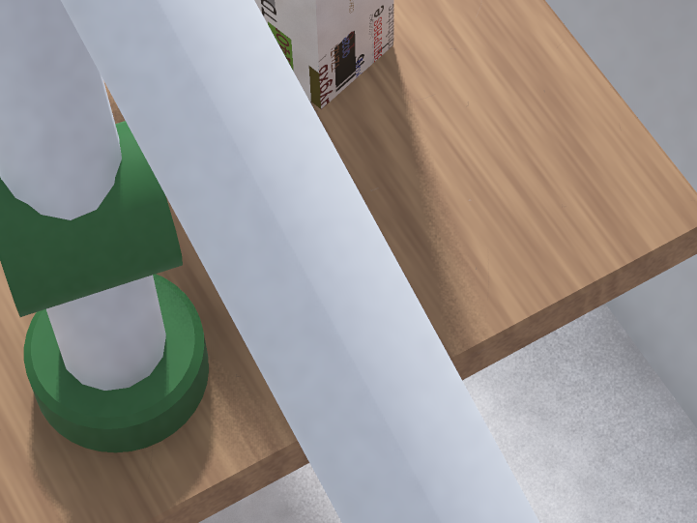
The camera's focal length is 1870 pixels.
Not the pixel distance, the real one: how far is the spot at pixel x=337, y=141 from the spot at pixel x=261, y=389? ~144 mm
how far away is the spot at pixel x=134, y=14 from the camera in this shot ~511 mm
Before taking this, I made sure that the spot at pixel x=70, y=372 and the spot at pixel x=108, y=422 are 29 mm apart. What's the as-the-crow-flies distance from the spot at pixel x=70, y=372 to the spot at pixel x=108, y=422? 29 mm
